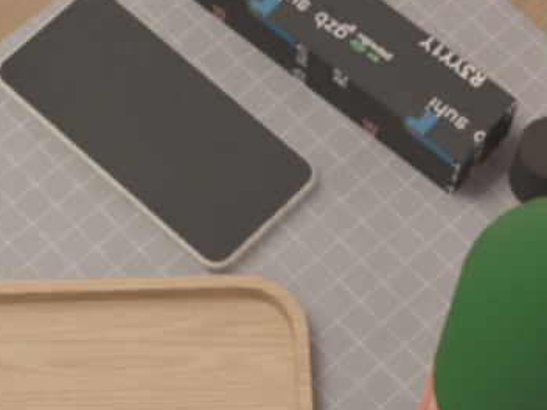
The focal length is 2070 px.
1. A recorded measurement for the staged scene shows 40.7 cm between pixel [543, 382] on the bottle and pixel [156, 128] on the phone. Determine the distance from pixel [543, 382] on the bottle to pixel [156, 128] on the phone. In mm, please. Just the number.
407
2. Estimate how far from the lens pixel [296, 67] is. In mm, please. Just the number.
1198
